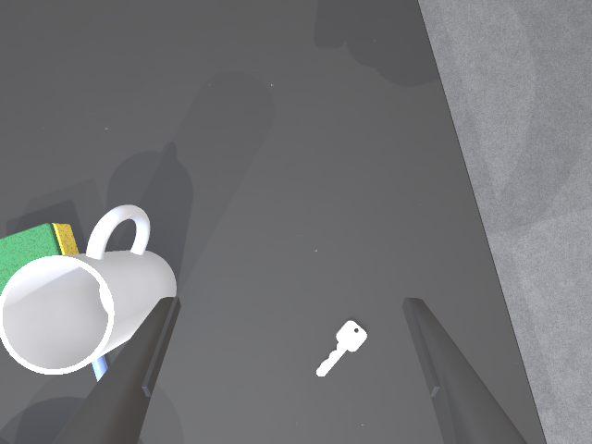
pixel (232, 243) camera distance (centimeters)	30
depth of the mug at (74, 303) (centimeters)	26
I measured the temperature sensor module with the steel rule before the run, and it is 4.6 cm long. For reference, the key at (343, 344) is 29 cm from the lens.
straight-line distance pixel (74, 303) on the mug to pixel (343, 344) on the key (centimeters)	21
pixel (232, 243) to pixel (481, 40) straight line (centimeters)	130
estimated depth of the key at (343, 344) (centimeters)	29
